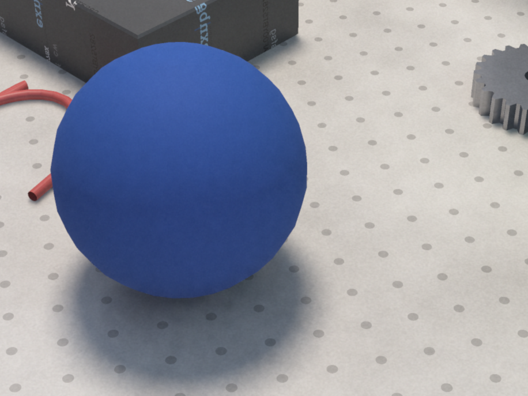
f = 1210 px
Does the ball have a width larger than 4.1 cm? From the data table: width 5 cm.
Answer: Yes.
